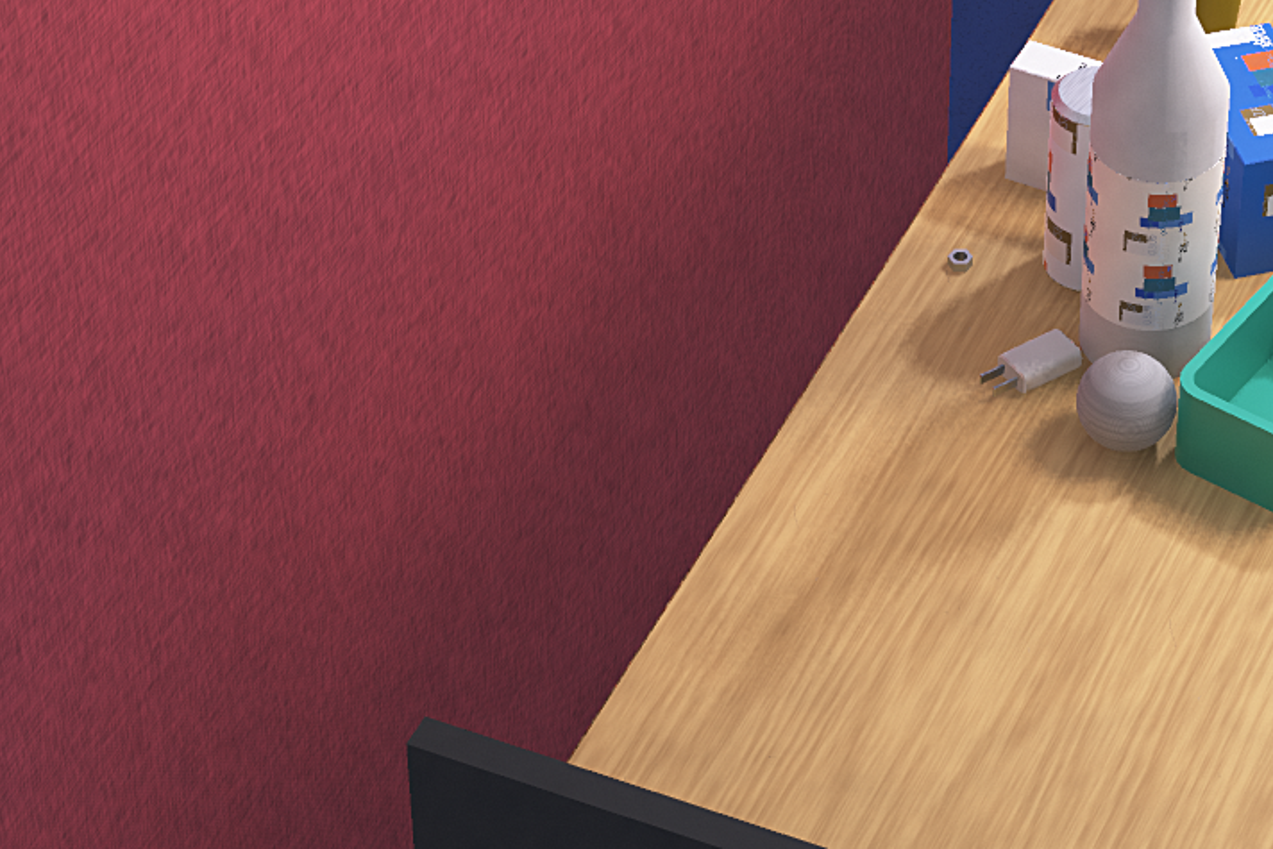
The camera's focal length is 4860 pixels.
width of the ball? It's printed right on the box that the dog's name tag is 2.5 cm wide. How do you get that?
Distance from the camera ≈ 270.0 cm
Edges: (1091, 365), (1161, 436)
Apparent span = √((1161 - 1091)² + (436 - 365)²) = 100 px
Real span = distance from the camera × apparent span / focal length = 270.0 × 100 / 4860 = 5.6 cm
